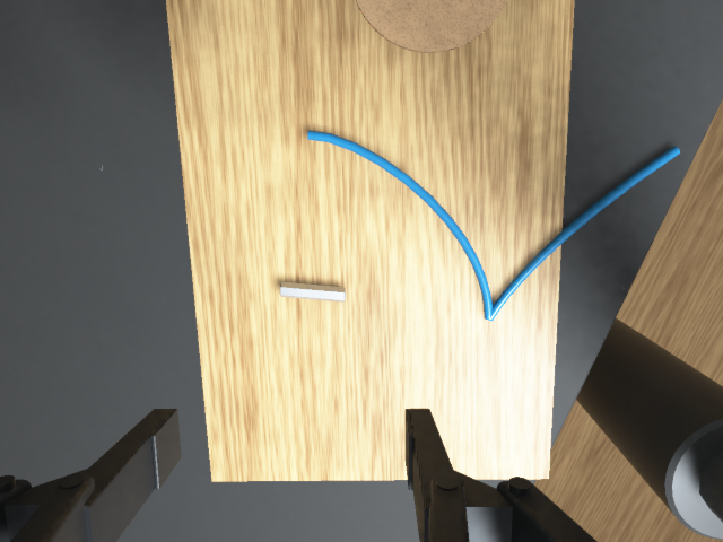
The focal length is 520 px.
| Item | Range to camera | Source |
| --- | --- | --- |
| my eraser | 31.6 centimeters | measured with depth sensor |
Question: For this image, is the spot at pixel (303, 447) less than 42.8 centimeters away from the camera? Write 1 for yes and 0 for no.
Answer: 1

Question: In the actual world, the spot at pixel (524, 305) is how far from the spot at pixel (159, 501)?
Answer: 28.8 centimeters

